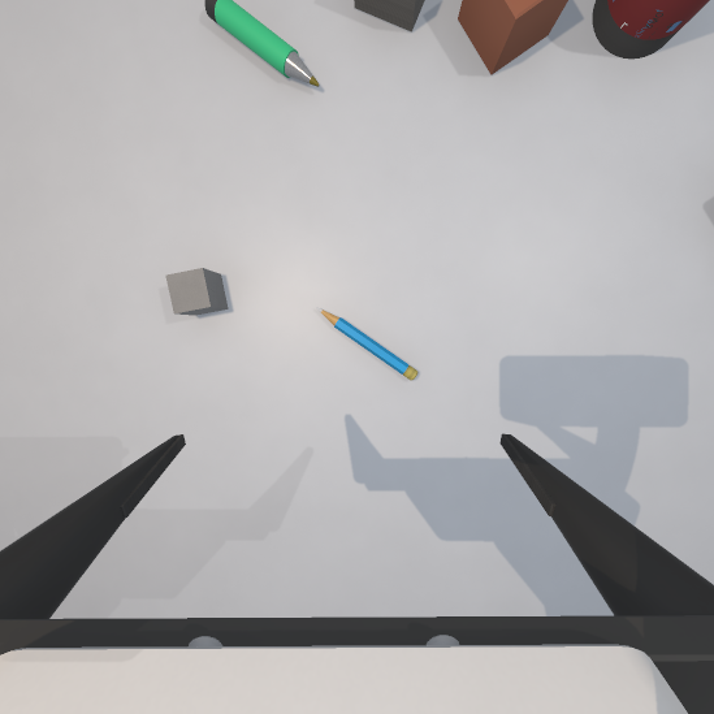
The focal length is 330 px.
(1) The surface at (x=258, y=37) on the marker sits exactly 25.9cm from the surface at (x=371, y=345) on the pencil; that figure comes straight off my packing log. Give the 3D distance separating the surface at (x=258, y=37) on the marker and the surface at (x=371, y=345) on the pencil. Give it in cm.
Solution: 25.9
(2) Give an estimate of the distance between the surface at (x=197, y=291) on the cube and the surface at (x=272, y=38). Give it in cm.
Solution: 20.7
